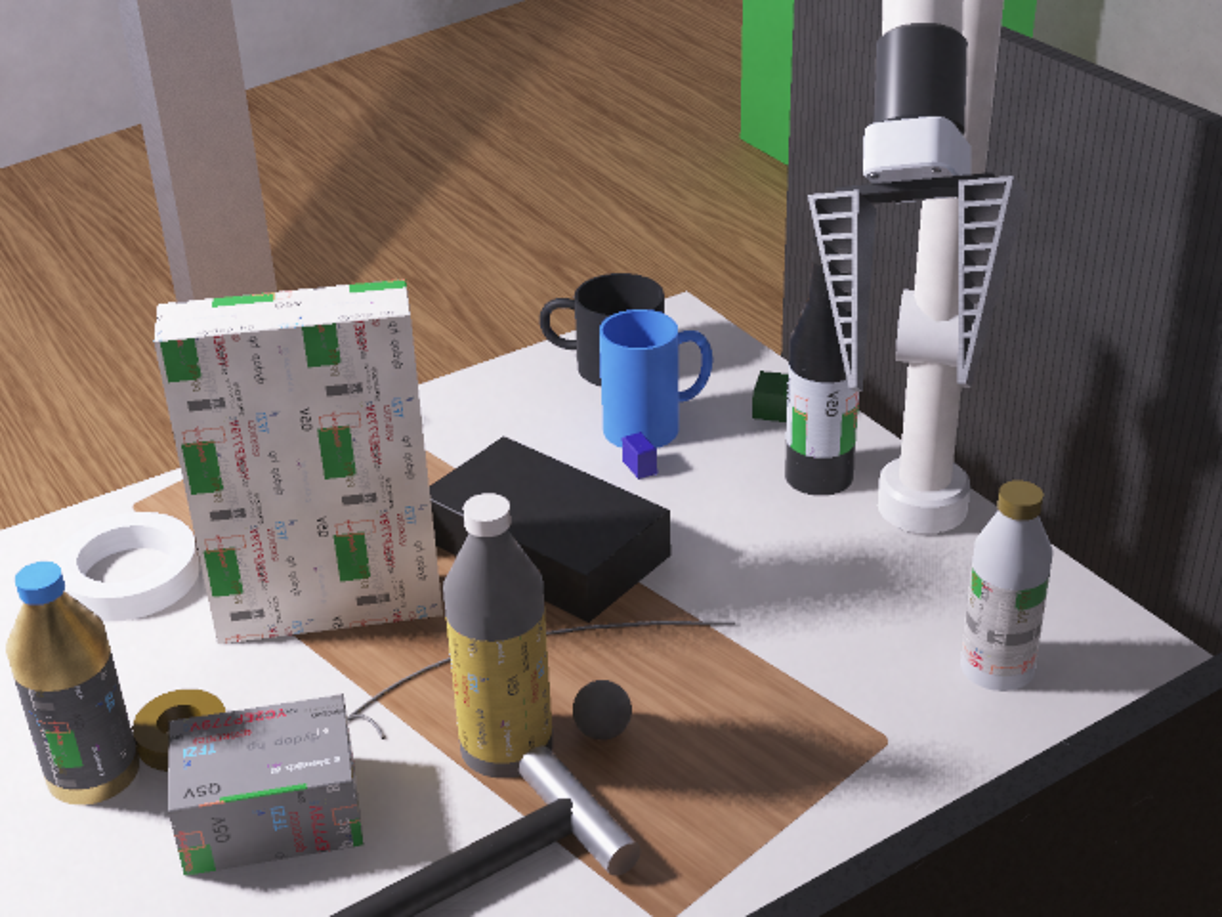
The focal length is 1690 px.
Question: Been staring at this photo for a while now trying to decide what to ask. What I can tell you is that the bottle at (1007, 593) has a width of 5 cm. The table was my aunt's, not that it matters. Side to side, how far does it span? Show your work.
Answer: Physical span = 5.0 cm (as stated)
There's nothing to calculate: the width is 5.0 cm.
